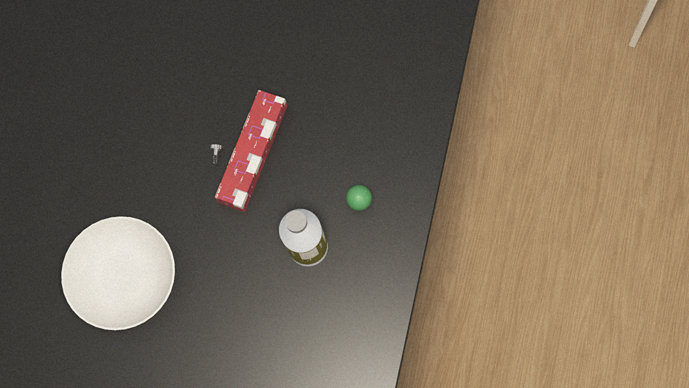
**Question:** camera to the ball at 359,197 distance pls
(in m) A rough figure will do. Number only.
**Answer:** 1.8

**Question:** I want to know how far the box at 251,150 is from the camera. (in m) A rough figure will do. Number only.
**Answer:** 1.8

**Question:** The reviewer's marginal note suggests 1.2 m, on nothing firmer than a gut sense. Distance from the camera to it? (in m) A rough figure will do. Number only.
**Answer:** 1.8

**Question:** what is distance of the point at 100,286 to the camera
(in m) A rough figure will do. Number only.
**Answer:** 1.8

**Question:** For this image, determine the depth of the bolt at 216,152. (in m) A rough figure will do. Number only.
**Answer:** 1.8

